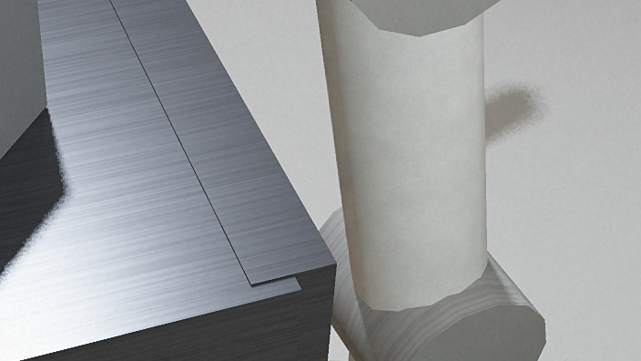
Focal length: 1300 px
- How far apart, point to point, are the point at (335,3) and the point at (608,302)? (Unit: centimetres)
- about 138.1 cm
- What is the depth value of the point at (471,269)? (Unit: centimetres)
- about 61.1 cm
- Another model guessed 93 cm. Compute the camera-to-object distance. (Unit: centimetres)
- about 61.1 cm
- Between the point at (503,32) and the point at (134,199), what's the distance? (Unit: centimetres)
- about 206.7 cm
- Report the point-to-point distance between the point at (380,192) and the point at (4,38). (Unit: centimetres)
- about 33.8 cm
